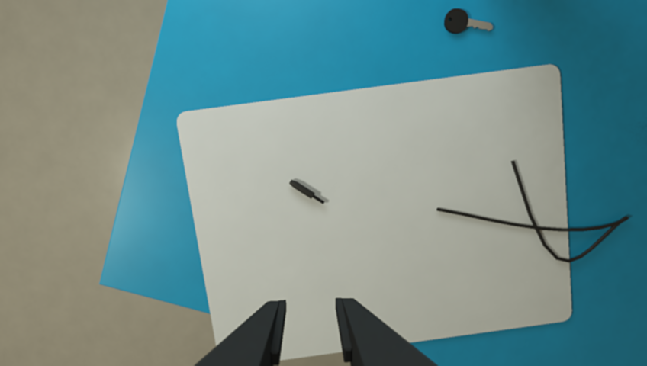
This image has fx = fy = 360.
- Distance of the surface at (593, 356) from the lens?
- 420 millimetres
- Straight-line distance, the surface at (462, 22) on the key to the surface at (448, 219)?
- 208 millimetres
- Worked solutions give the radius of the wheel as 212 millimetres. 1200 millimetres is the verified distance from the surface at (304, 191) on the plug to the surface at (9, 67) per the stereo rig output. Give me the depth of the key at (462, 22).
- 355 millimetres
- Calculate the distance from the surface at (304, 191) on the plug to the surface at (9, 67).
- 1200 millimetres
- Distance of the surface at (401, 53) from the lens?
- 361 millimetres
